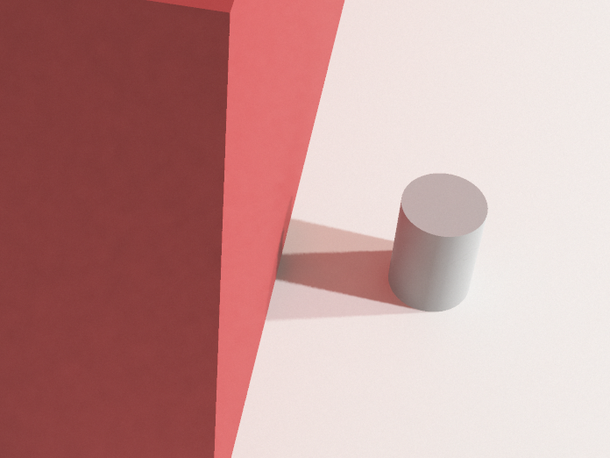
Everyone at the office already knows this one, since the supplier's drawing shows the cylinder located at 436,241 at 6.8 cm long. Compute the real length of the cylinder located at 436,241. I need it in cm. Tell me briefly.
You said it's 6.8 cm.
